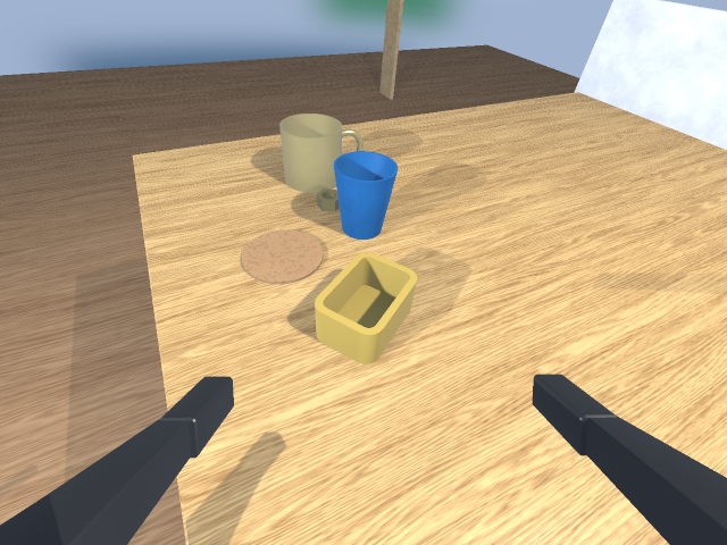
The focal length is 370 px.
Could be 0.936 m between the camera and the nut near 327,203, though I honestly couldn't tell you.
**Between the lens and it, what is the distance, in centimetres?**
51.9cm from the camera.

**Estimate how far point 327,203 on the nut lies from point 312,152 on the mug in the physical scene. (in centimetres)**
Around 7.5cm, point to point.

